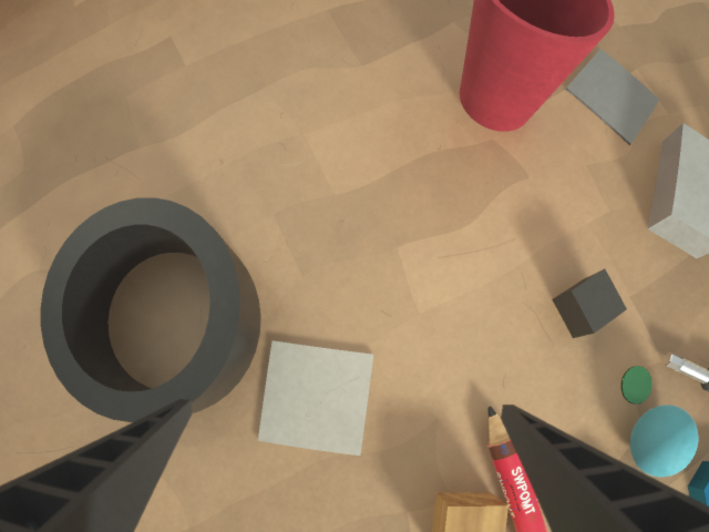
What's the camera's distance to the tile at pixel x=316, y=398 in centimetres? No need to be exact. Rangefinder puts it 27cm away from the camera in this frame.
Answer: From what you told me, 27cm.
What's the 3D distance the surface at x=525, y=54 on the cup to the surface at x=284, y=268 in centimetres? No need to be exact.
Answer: I get 19cm.
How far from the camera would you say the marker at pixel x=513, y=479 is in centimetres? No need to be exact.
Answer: It's 25cm away.
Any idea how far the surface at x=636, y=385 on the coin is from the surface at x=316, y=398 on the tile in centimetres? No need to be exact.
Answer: Straight line: 21cm.
